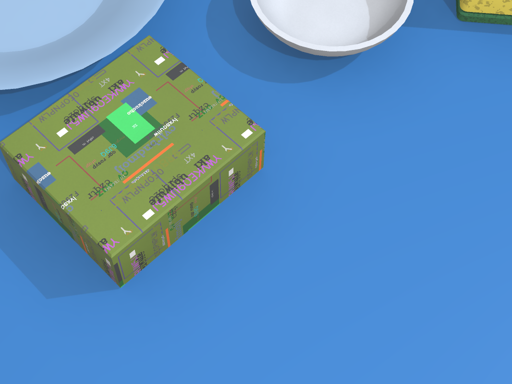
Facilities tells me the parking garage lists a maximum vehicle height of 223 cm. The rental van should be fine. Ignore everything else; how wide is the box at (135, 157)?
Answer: about 8.9 cm
